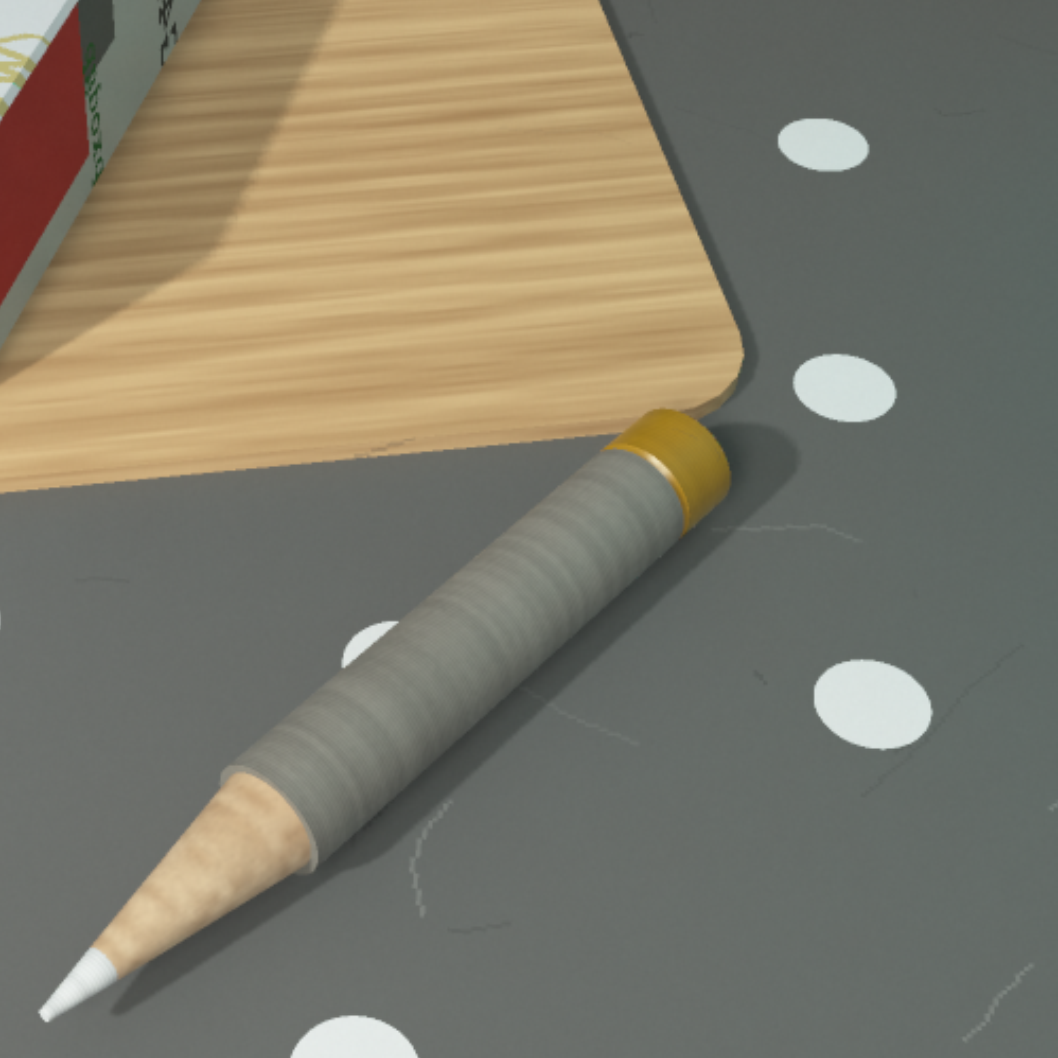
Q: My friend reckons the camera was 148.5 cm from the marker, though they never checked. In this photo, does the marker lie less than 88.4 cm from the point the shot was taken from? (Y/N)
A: Y.
